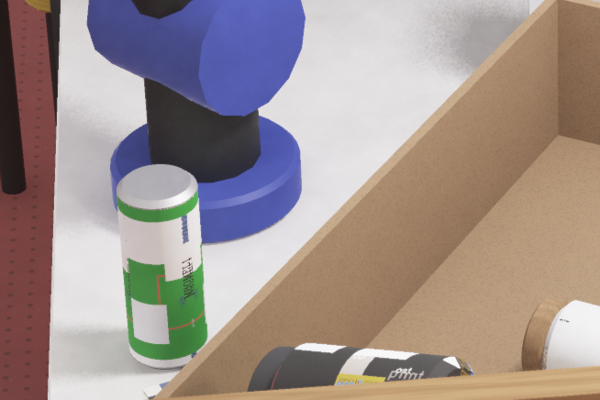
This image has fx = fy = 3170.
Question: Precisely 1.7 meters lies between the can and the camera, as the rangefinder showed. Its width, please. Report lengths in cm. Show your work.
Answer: Depth ≈ 170.0 cm (from the question)
Endpoints: (123, 269), (202, 264)
Apparent size = √((202 − 123)² + (269 − 264)²) = 79 px
Real size = depth × apparent size / focal length = 170.0 × 79 / 3170 = 4.2 cm
